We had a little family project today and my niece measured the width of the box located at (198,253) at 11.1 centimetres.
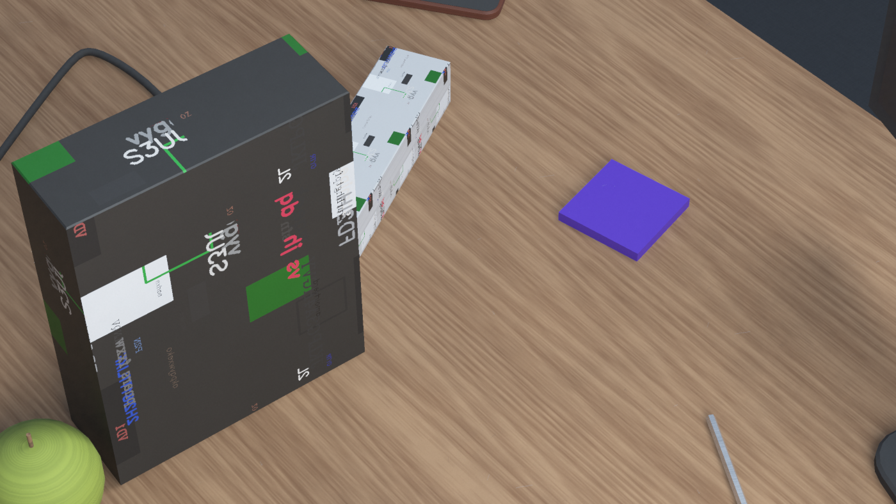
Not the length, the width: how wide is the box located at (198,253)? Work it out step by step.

Real span = 11.1 cm, as given
So the width is 11.1 cm.
